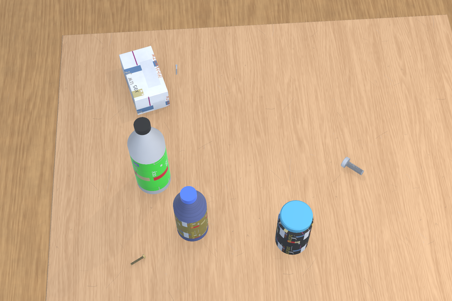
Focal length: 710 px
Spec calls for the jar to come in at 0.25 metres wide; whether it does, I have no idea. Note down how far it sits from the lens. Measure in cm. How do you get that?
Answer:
Real size ≈ 6.2 cm
Opposite edges: (277, 223), (310, 231)
Size in the image = sqrt((310 - 277)^2 + (231 - 223)^2) = 34 px
Depth = focal length * real size / size in the image = 710 * 6.2 / 34 = 129.5 cm
